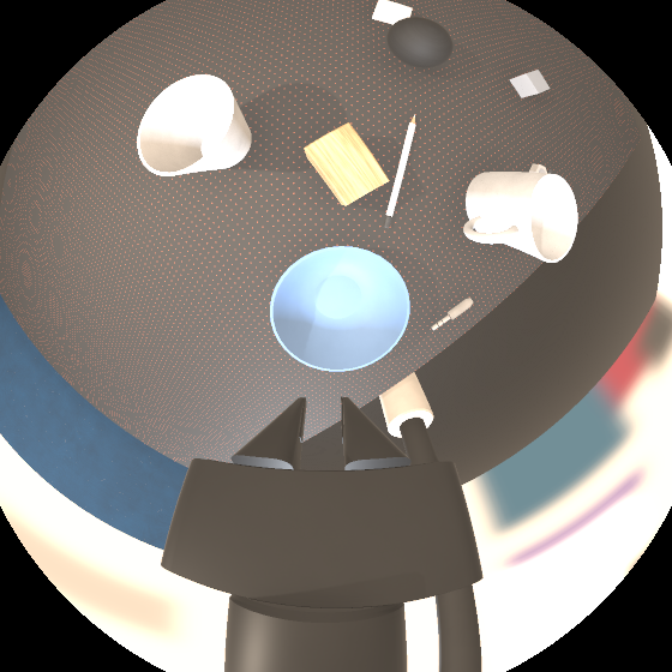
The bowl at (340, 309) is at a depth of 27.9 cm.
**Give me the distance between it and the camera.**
The depth is 27.9 cm.

